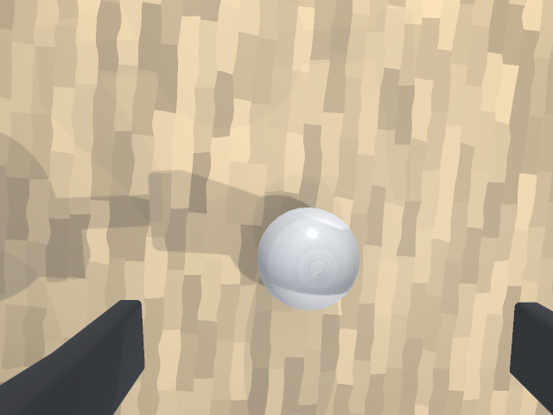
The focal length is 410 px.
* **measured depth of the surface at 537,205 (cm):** 20.6
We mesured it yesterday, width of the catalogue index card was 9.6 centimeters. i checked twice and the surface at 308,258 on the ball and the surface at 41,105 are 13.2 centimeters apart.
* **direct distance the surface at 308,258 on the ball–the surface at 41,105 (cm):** 13.2
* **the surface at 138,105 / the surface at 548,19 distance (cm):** 20
